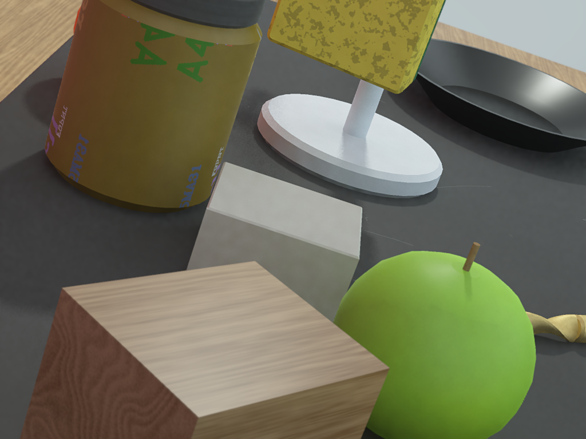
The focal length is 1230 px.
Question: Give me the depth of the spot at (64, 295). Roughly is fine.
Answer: approx. 35cm

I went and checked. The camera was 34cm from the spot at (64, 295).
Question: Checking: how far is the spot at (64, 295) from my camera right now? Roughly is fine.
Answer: 34cm

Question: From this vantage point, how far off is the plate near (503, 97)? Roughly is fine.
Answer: approx. 88cm

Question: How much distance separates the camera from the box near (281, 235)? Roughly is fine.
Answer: approx. 48cm

